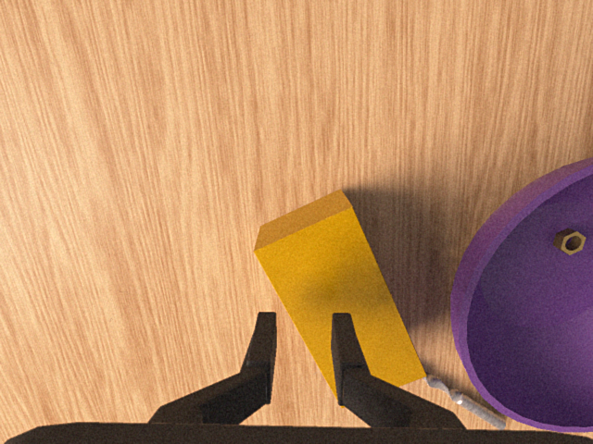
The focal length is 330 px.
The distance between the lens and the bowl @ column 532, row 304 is 160 millimetres.
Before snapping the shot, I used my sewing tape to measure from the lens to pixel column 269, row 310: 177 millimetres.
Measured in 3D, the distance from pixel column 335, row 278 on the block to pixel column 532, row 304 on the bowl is 115 millimetres.
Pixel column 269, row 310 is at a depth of 177 millimetres.
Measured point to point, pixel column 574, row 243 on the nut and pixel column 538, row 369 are 67 millimetres apart.
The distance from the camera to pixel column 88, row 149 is 150 millimetres.
